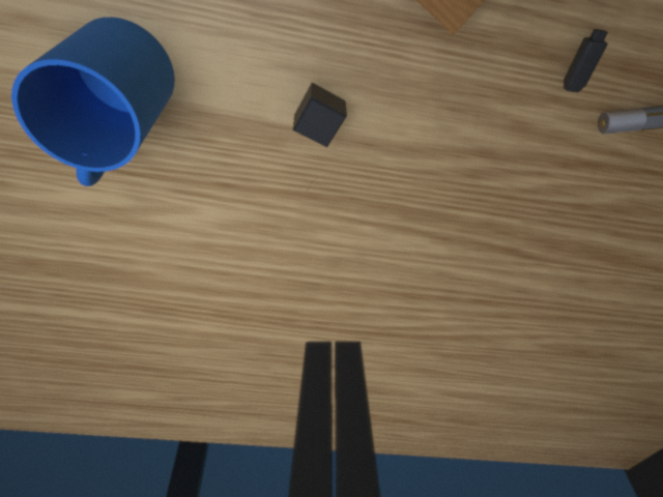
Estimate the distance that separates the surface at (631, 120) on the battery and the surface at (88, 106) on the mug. My estimate is 43.1 cm.
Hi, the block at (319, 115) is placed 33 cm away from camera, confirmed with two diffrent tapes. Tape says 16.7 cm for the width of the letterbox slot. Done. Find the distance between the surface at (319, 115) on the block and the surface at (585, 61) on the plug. 20.4 cm
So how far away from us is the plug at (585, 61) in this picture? That's 32.5 cm.
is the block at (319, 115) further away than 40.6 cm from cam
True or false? false
